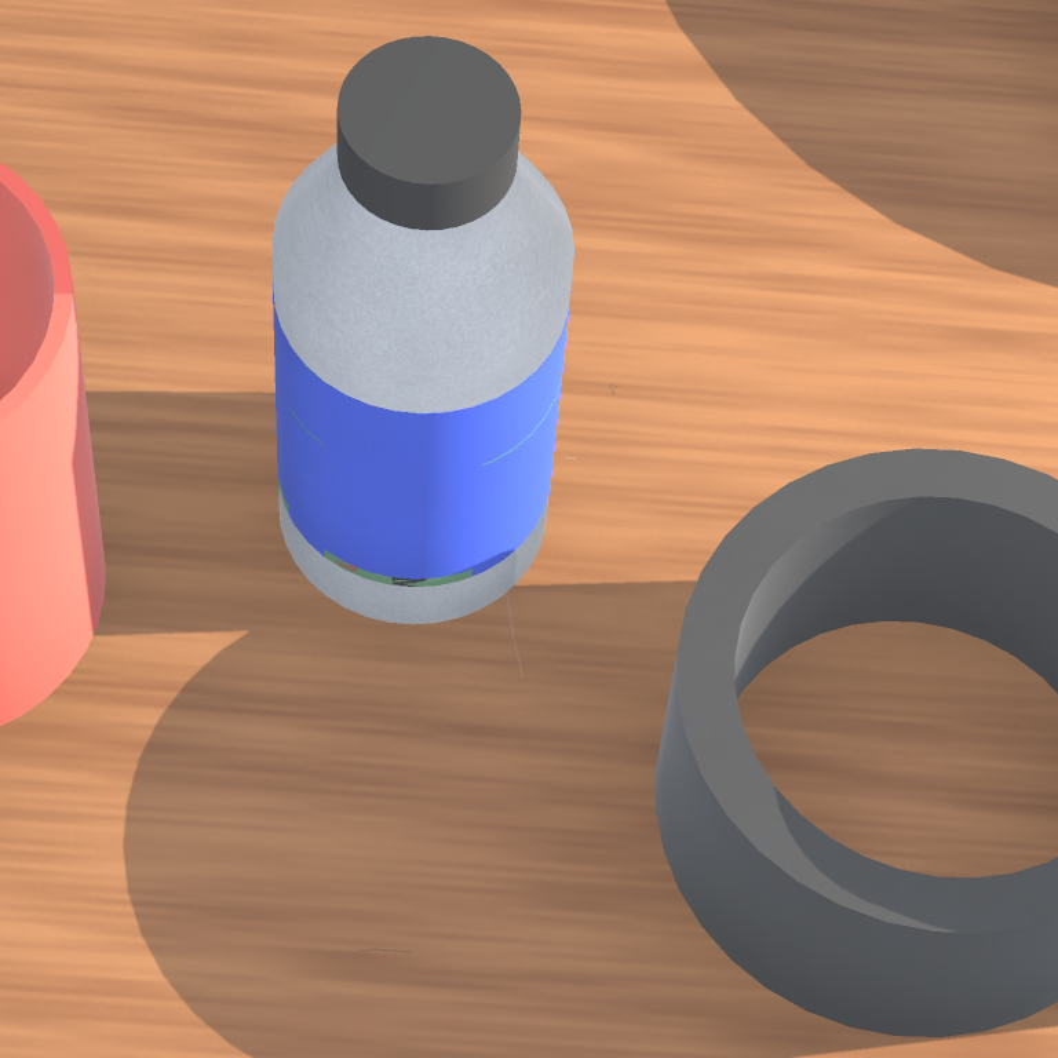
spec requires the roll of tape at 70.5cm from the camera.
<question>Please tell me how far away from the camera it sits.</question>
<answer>66.2cm</answer>
